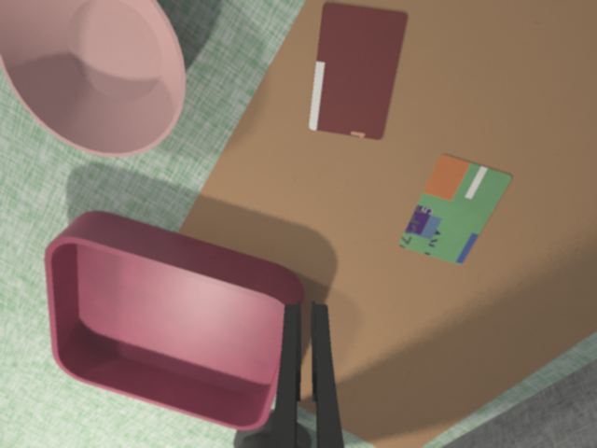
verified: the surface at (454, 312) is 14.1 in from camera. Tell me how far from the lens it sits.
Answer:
14.1 in
